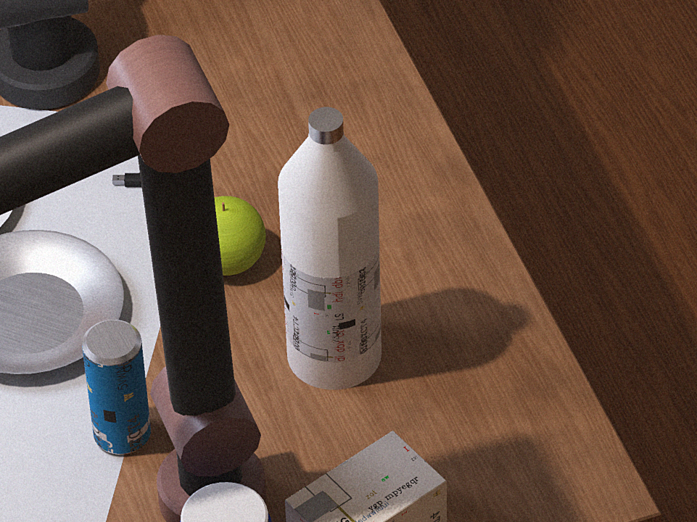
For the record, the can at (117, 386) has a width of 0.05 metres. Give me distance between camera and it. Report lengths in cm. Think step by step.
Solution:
True size = 5.0 cm, as given
Edges: (88, 390), (145, 383)
Size in the image = √((145 − 88)² + (390 − 383)²) = 57 px
Focal length ≈ 3220 px
Depth = focal length × true size ÷ size in the image = 3220 × 5.0 ÷ 57 = 282.5 cm
